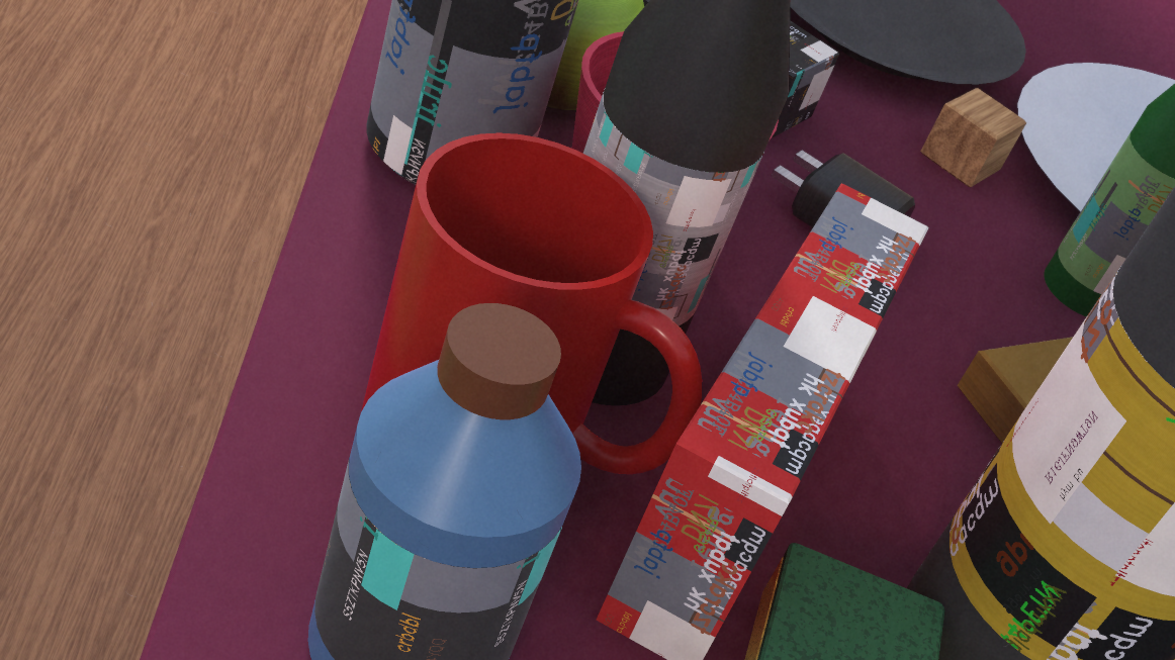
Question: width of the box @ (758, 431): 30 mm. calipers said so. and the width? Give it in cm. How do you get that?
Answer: Real span = 3.0 cm (from the question)
No estimate is needed, so the answer is 3.0 cm.
